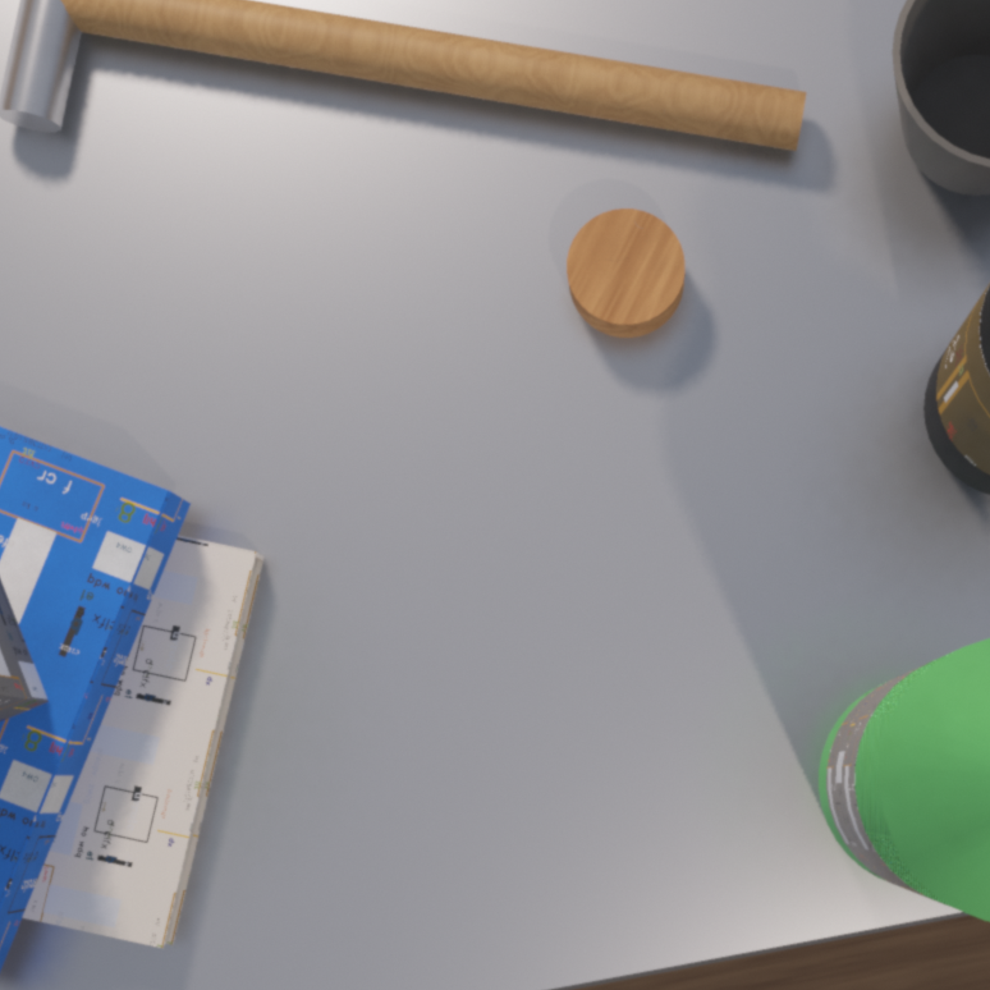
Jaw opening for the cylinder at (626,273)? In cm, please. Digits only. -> 4.8
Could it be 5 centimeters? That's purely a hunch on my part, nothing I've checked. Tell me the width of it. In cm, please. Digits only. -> 4.8
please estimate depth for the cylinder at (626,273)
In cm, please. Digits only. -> 85.3
